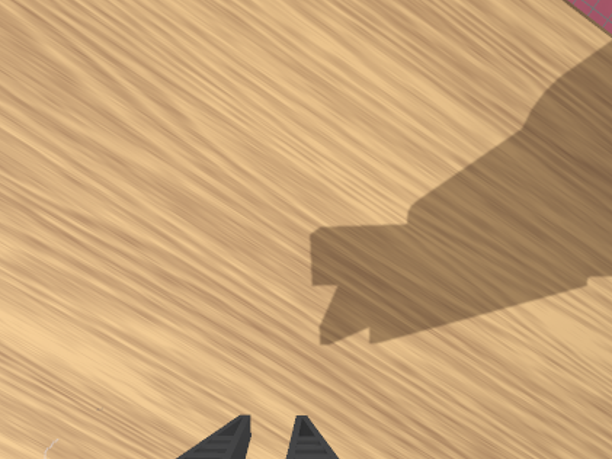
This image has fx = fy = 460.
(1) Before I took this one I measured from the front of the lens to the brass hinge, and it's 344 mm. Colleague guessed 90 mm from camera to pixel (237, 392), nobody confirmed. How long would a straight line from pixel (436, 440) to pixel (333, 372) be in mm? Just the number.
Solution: 48
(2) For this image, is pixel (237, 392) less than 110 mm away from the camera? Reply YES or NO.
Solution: NO
